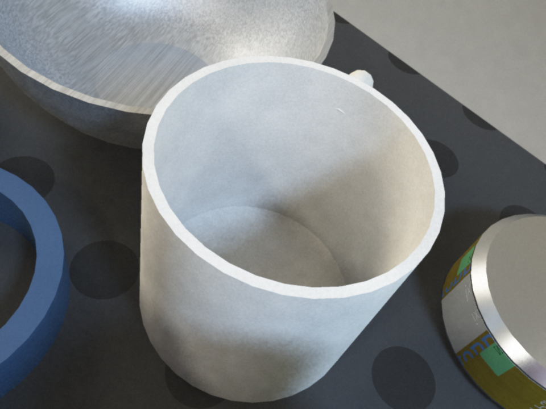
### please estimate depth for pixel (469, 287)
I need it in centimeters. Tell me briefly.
It's roughly 21.6 cm from the lens.

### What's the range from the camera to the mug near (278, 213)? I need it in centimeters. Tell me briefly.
It's 24.8 cm away.

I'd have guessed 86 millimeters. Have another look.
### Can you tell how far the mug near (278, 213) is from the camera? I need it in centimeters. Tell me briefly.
Around 24.8 cm.

